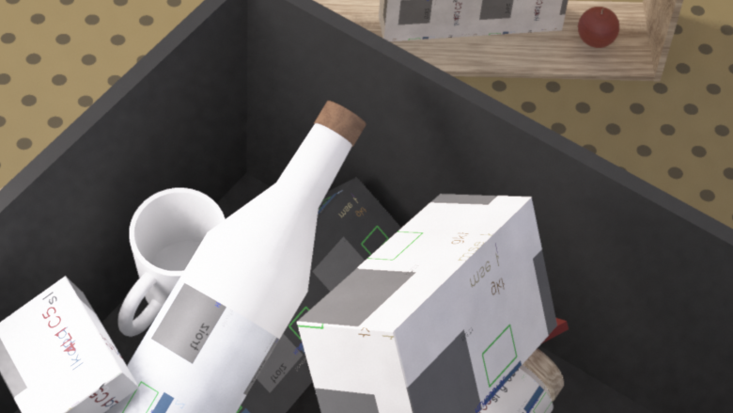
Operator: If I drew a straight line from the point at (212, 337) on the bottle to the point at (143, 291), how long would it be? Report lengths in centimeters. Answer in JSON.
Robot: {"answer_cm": 9.2}
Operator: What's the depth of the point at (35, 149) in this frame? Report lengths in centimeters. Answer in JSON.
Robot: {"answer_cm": 259.9}
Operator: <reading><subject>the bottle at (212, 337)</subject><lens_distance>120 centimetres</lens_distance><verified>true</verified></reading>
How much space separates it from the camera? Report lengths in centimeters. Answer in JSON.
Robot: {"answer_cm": 120}
